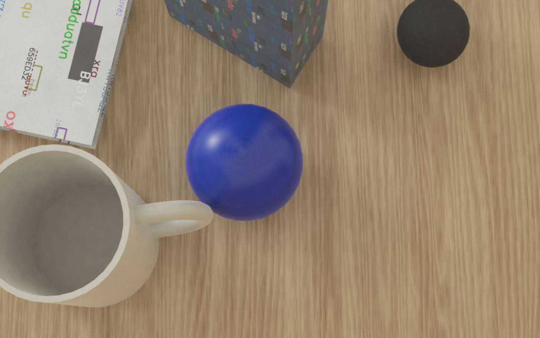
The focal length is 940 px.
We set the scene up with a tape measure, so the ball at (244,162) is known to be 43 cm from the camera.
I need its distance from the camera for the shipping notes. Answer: 43 cm
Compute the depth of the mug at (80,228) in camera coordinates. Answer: 47.9 cm
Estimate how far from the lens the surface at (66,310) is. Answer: 47.6 cm
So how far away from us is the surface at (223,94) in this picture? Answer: 49.4 cm
